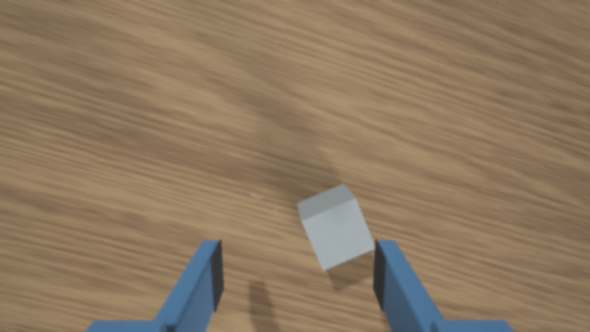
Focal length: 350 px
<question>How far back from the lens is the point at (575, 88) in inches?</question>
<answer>7.1 inches or so.</answer>
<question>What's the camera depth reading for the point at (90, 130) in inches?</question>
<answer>6.6 inches, roughly.</answer>
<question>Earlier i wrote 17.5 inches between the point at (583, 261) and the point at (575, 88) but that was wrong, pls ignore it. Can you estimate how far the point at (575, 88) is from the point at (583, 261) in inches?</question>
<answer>Close to 3.9 inches.</answer>
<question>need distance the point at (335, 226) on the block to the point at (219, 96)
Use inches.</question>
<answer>About 3.2 inches, straight-line.</answer>
